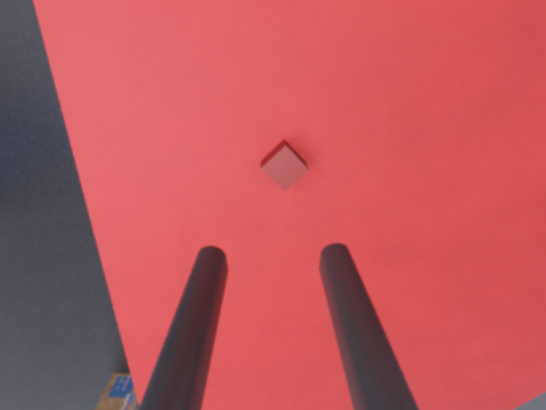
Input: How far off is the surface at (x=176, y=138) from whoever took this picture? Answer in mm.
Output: 177 millimetres.
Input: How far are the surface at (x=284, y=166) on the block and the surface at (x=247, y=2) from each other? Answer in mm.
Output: 102 millimetres.
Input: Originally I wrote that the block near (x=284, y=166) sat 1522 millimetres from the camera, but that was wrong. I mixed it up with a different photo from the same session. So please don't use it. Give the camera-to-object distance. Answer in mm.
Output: 174 millimetres.
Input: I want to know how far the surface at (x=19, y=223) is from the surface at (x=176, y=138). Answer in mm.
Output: 1612 millimetres.
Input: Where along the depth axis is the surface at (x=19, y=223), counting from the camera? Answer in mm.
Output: 1187 millimetres.
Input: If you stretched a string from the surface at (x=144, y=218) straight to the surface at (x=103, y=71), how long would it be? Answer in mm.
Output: 120 millimetres.
